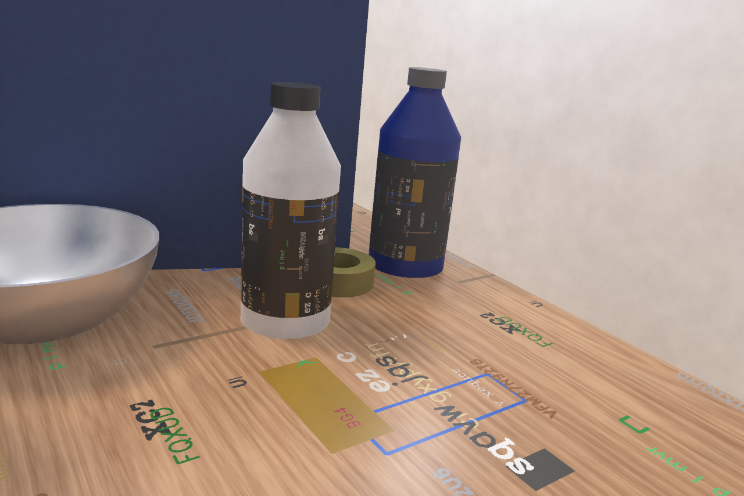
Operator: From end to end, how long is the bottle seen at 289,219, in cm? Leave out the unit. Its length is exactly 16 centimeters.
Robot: 16
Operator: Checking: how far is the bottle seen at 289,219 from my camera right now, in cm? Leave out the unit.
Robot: 37.4
